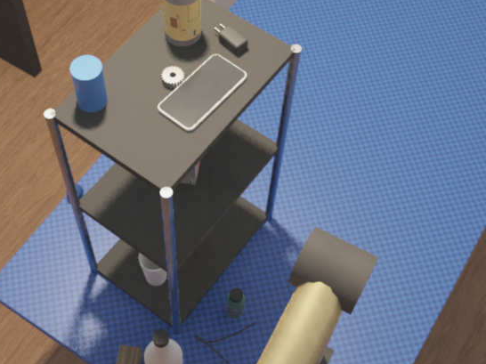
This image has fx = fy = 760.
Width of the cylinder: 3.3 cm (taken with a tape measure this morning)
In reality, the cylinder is 3.3 cm wide.
